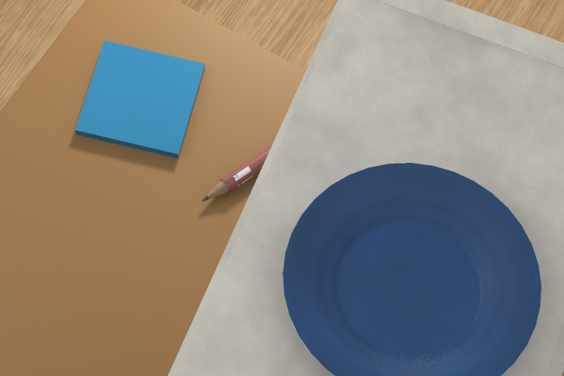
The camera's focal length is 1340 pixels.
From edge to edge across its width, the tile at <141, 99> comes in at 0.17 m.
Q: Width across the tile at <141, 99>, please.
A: 0.17 m
